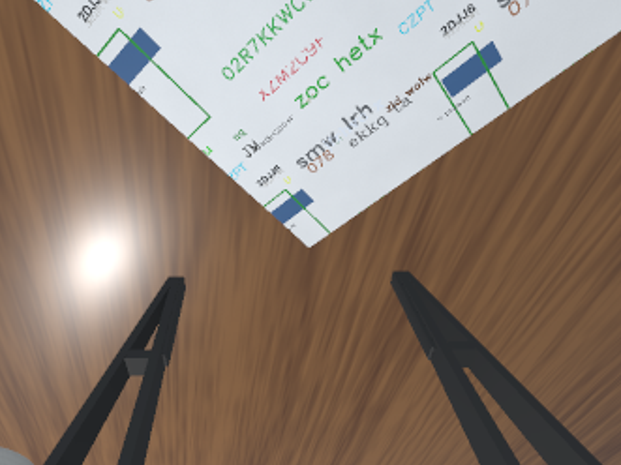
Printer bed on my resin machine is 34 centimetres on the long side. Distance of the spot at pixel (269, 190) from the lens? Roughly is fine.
18 centimetres
